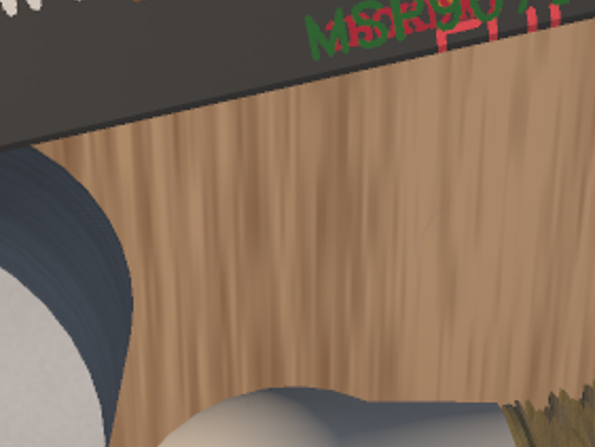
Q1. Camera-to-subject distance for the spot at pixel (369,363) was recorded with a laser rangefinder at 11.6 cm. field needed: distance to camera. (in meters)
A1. 0.116m.

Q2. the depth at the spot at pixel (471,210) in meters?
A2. 0.112m.

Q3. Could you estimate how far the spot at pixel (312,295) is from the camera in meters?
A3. 0.114m.

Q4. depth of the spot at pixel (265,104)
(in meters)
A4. 0.108m.

